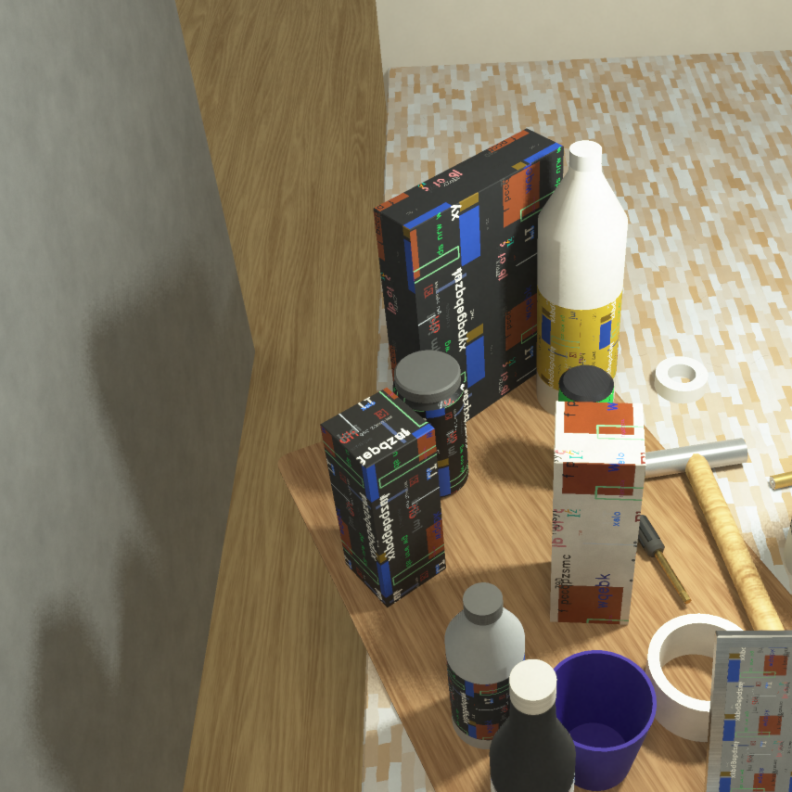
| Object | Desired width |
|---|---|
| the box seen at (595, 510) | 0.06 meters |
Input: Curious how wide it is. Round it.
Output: Somewhere near 0.07 meters.
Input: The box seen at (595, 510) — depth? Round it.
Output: The camera is 0.88 meters from the box seen at (595, 510).
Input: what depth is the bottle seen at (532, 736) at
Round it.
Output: I'd say 0.7 meters.
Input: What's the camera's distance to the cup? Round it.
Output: Its depth is about 0.9 meters.
